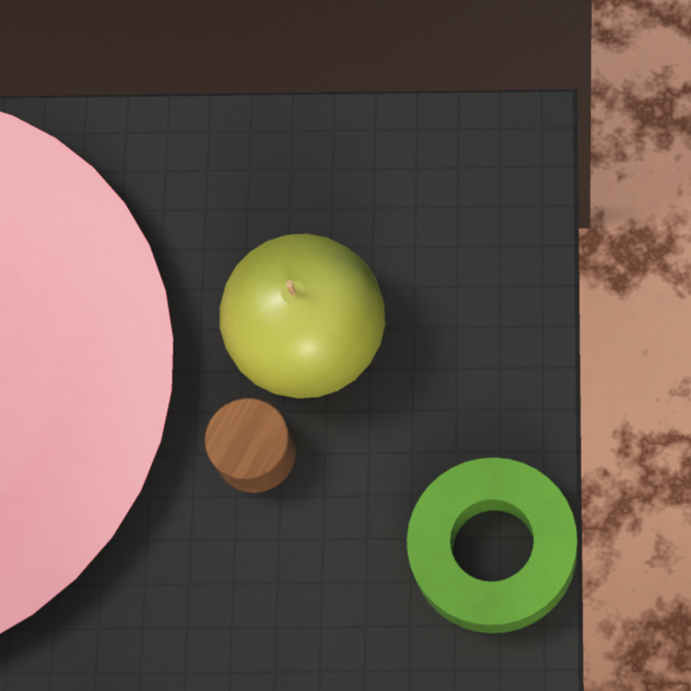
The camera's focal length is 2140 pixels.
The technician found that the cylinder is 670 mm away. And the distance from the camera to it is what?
The camera is 670 mm from the cylinder.

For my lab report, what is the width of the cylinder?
25 mm

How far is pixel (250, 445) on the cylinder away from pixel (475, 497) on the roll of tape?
I get 72 mm.

